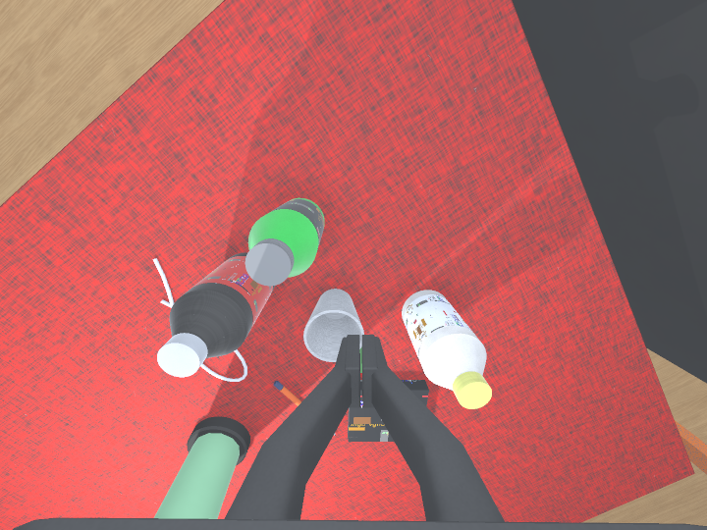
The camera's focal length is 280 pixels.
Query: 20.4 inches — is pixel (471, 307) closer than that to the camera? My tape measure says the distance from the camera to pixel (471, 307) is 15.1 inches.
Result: yes
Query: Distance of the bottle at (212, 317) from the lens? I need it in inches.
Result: 8.9 inches
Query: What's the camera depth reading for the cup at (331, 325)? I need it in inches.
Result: 14.3 inches
